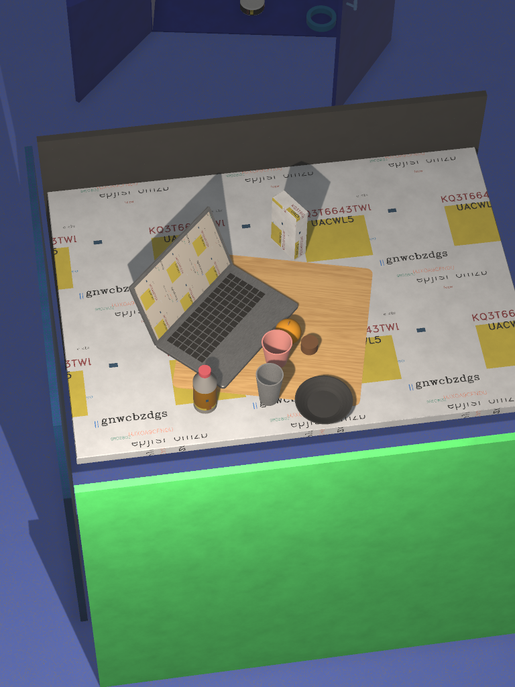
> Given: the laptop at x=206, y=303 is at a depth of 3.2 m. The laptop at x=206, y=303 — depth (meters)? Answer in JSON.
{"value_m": 3.2}
